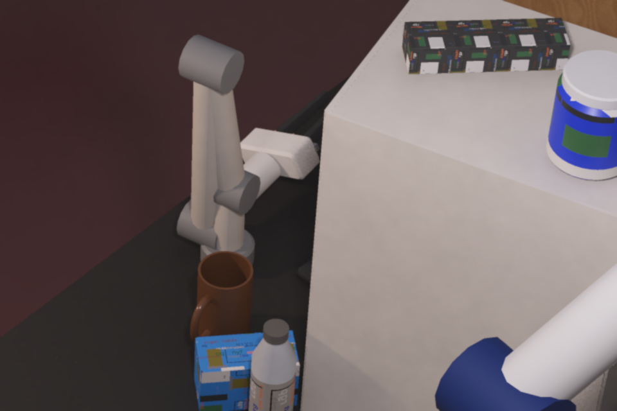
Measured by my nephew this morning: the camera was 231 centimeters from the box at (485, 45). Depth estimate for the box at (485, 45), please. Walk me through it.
Distance from the camera = 231.0 cm (your figure)
There's nothing to calculate: the depth is 231.0 cm.
